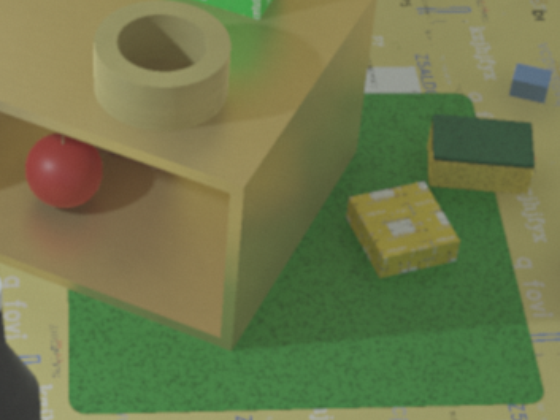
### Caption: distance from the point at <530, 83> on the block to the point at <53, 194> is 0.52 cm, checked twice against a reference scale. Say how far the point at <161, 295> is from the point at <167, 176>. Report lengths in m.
0.16 m

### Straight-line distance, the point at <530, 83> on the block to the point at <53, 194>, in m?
About 0.52 m, going by the photo. Is 0.52 cm a typo?

